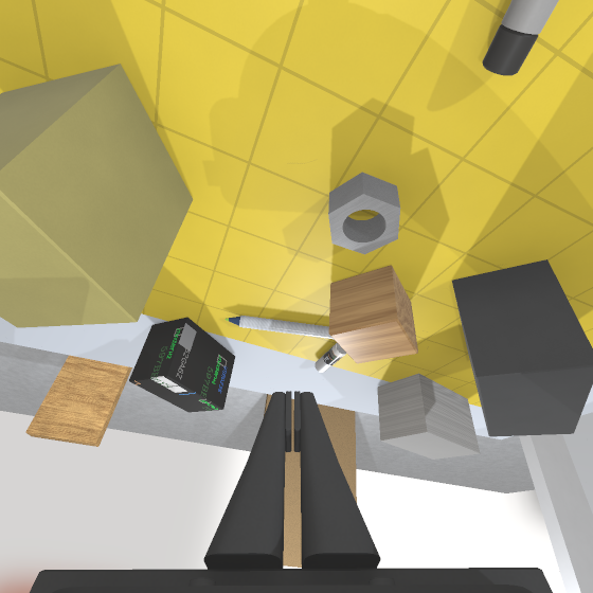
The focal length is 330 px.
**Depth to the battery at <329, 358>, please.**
33.7 cm.

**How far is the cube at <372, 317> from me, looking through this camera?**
22.1 cm.

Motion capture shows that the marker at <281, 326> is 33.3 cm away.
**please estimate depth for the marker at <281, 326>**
33.3 cm.

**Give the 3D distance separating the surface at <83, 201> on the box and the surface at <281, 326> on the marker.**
21.9 cm.

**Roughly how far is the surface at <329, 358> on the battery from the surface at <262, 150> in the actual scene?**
23.8 cm.

